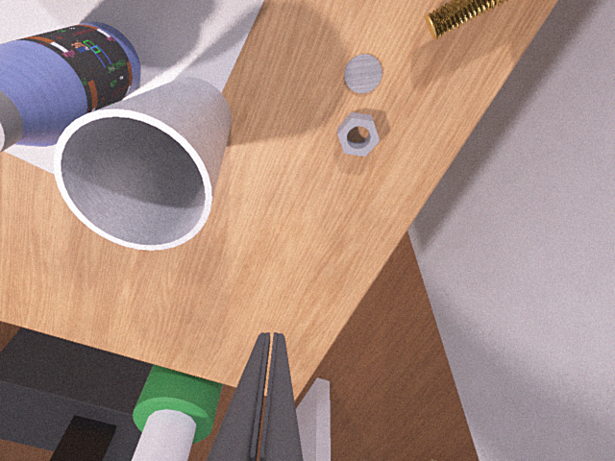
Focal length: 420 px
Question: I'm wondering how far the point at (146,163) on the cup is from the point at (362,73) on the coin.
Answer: Approx. 15.3 centimeters.

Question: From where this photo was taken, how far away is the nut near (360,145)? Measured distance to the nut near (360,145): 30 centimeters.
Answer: 30 centimeters.

